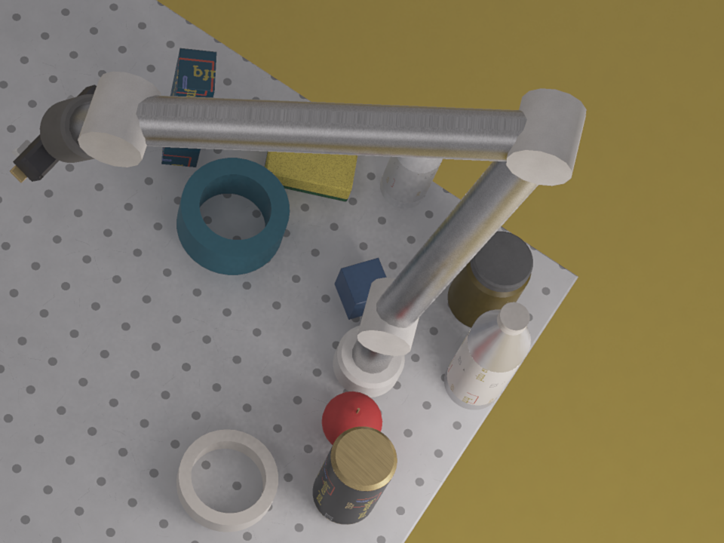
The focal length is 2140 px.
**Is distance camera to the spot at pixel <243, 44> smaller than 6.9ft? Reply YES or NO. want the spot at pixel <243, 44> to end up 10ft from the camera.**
NO

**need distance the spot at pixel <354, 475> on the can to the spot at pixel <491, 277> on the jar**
0.9ft

